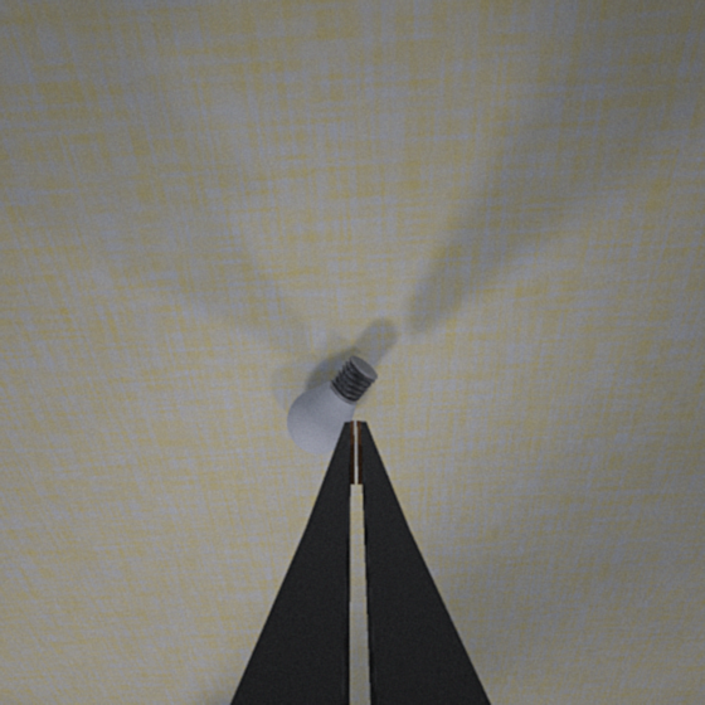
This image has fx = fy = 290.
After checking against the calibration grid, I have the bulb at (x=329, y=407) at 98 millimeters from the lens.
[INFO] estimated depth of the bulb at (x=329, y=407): 98 millimeters
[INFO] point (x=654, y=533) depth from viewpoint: 145 millimeters
